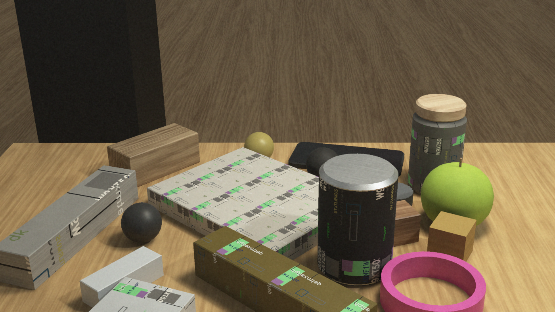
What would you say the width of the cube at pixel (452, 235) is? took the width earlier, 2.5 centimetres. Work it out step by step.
Actual span ≈ 2.5 cm (as stated)
There's nothing to calculate: the width is 2.5 cm.
